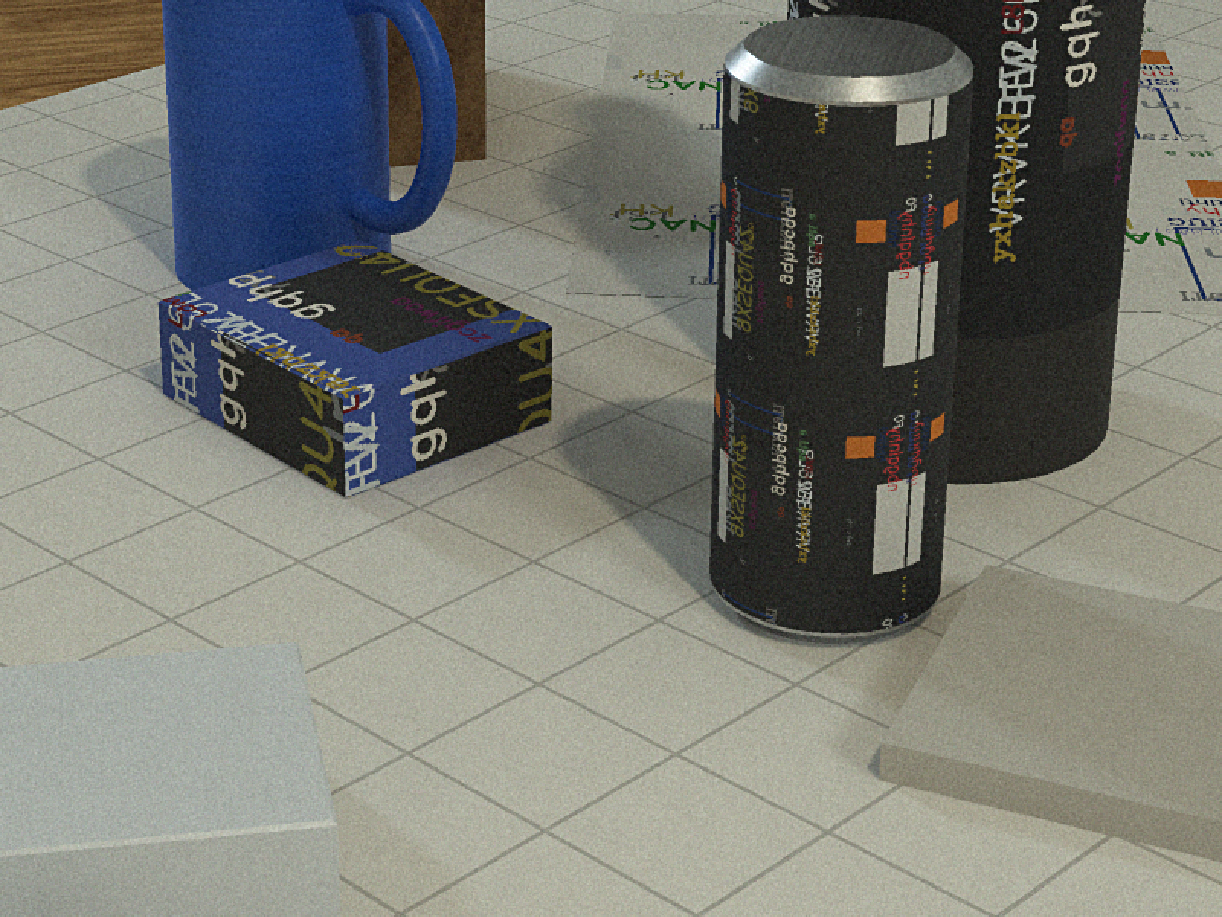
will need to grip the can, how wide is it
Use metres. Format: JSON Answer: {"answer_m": 0.051}
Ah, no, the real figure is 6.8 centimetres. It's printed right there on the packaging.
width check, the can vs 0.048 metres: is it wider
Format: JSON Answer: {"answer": true}
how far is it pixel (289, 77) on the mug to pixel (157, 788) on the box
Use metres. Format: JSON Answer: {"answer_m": 0.402}
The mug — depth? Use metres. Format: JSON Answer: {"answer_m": 1.005}
